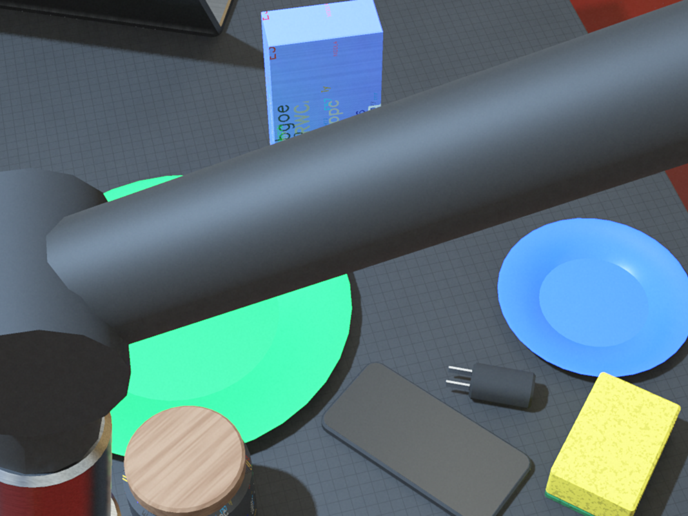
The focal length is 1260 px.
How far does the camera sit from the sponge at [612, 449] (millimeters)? 873 millimeters
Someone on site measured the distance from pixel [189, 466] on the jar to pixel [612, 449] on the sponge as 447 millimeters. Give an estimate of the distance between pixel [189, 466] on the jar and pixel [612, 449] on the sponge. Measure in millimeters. 447 millimeters
